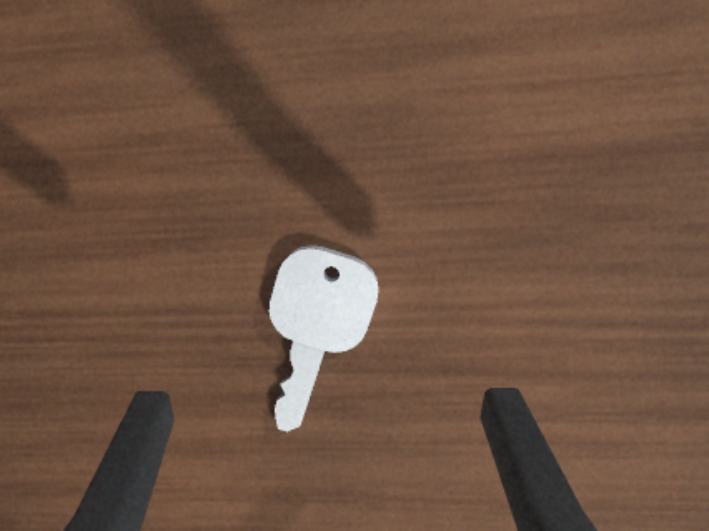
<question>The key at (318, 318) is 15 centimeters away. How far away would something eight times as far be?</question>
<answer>120 centimeters</answer>
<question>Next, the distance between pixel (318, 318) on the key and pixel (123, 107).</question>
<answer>7.3 centimeters</answer>
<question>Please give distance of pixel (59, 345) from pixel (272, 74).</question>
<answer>9.9 centimeters</answer>
